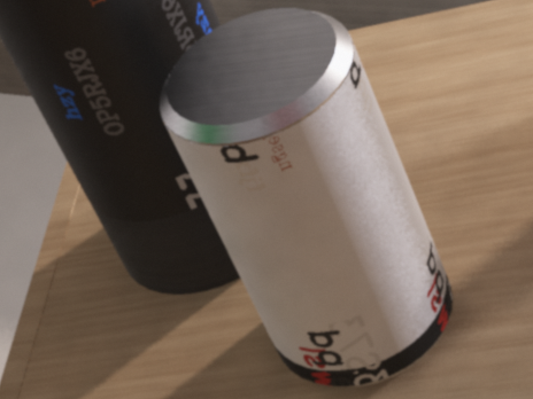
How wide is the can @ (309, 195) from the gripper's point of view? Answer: The can @ (309, 195) has a width of 6.4 centimeters.
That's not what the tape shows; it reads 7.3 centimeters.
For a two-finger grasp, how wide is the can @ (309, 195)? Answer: For the can @ (309, 195), the width is 7.3 centimeters.
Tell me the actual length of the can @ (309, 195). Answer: The longest visible dimension of the can @ (309, 195) is 15.2 centimeters.
